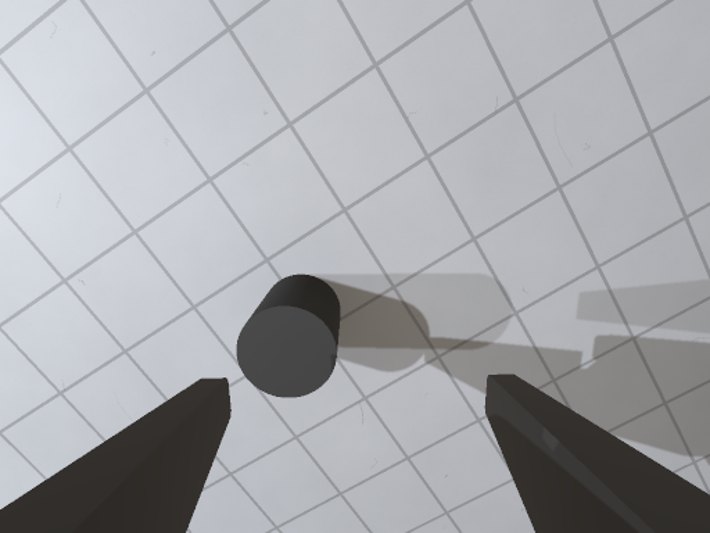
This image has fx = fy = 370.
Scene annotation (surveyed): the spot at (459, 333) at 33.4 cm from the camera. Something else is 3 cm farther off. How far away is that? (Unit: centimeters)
36.4 cm
